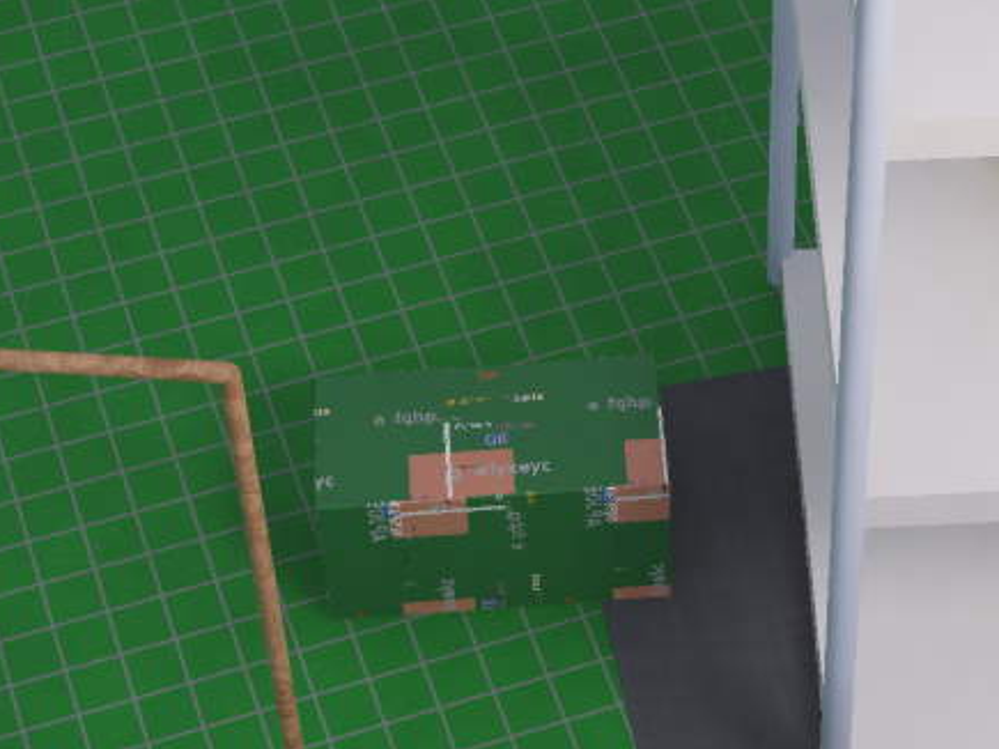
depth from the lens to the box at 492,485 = 1.33 metres.
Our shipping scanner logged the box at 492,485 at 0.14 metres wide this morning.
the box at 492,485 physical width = 0.14 metres.
